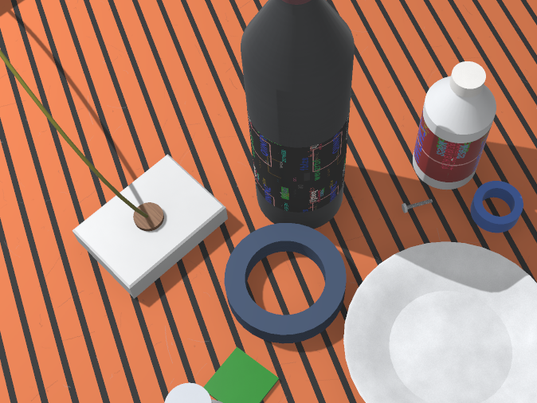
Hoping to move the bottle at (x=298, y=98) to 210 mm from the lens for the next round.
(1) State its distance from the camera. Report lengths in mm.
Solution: 639 mm
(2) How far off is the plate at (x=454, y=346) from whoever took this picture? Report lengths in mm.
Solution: 784 mm
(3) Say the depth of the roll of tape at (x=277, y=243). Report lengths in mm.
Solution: 813 mm
